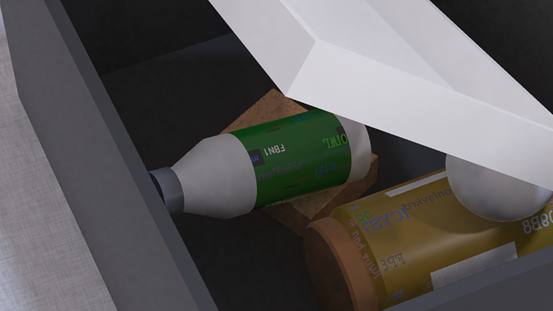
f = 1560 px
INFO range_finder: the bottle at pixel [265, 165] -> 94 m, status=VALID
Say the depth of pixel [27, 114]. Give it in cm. 108 centimetres.
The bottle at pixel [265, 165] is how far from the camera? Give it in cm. About 93.7 centimetres, going by the photo. Is 94 m a typo?
